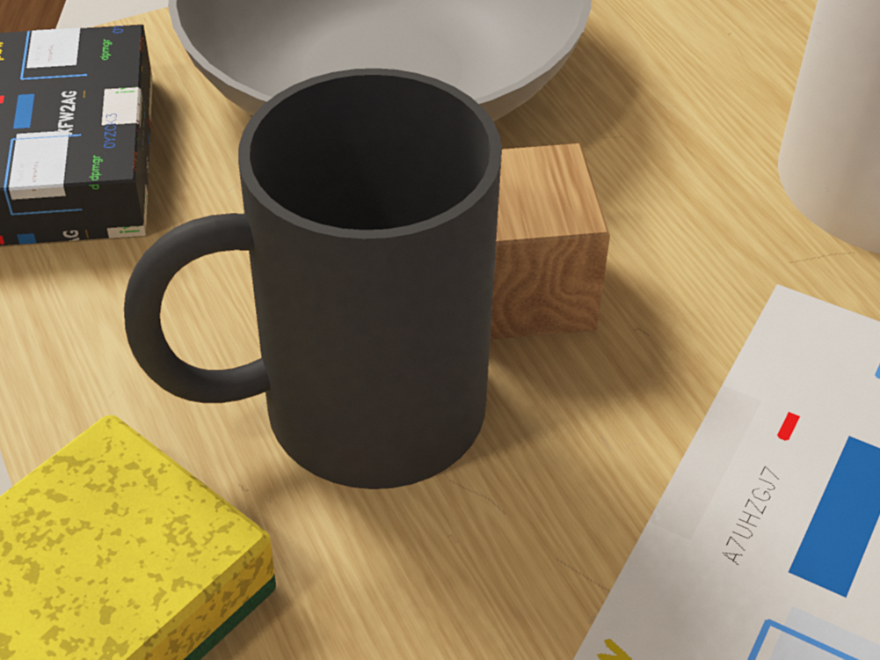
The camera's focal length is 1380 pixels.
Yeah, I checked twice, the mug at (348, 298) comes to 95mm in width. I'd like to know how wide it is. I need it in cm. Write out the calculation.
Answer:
True size = 9.5 cm, as given
Answer: 9.5 cm
